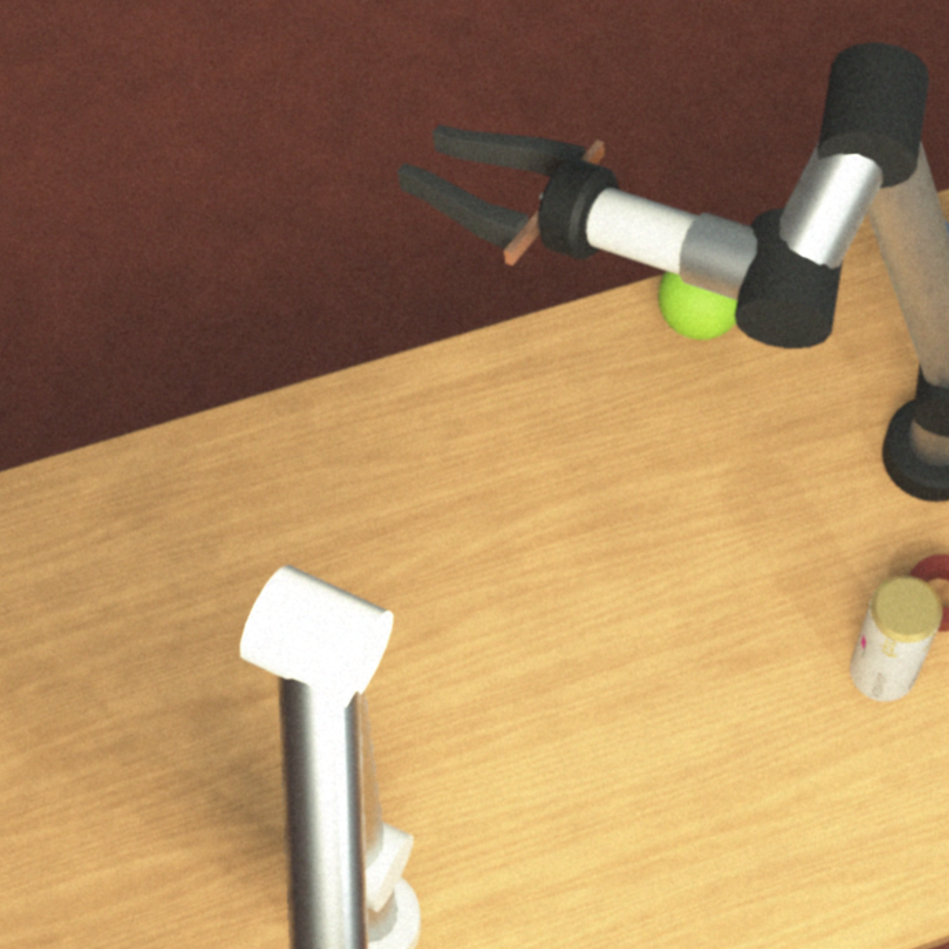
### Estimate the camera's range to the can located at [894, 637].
roughly 1.7 meters

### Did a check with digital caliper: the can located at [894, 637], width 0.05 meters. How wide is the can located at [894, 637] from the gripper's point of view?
0.05 meters

